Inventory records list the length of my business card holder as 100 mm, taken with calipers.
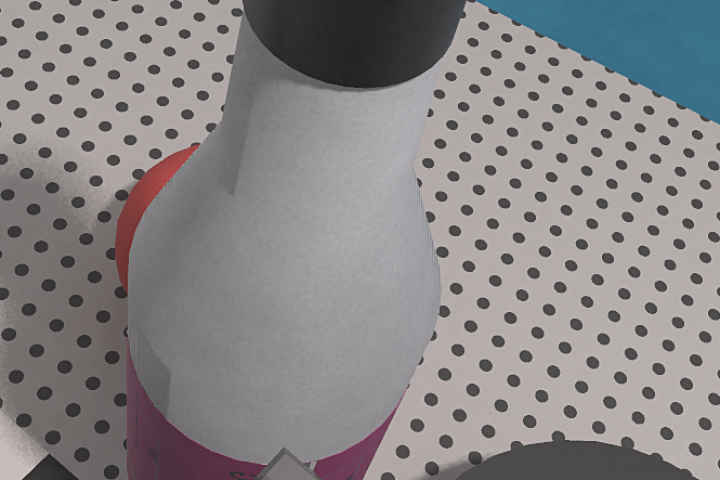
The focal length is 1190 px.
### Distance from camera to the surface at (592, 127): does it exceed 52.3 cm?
nope

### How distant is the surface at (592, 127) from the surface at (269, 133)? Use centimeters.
28.8 cm

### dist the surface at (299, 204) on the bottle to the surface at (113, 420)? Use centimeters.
19.2 cm

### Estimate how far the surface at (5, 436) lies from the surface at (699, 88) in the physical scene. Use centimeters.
130.7 cm

